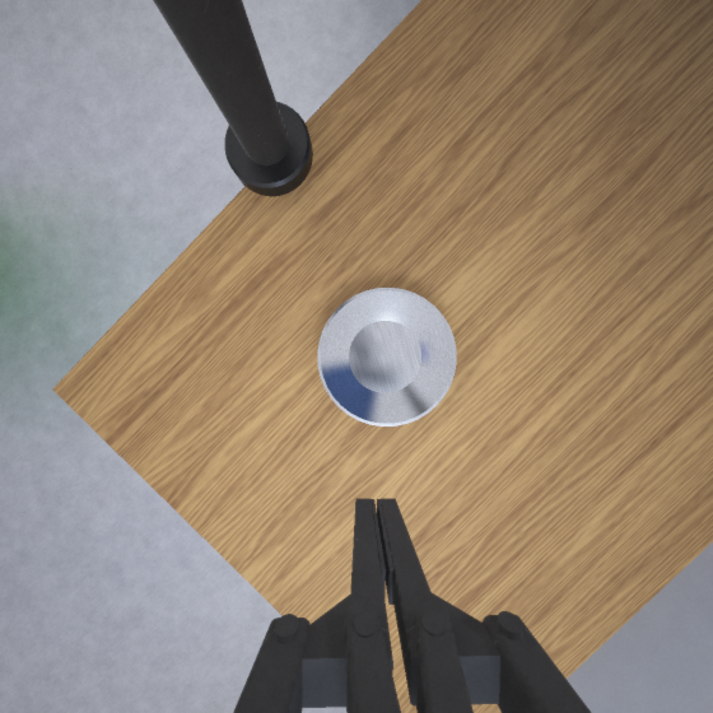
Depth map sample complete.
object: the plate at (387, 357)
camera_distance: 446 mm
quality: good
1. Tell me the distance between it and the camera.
Along the camera's viewing axis, the plate at (387, 357) is 446 mm out.
